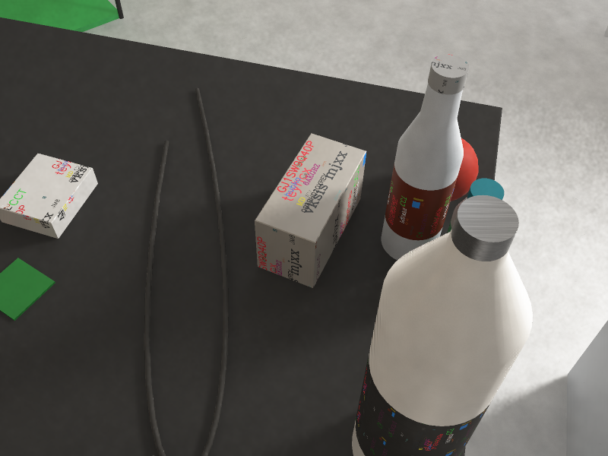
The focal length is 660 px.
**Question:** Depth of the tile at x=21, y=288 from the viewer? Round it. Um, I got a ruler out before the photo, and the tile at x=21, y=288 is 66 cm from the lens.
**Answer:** 66 cm

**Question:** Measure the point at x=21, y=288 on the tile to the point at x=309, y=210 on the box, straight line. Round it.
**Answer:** 30 cm

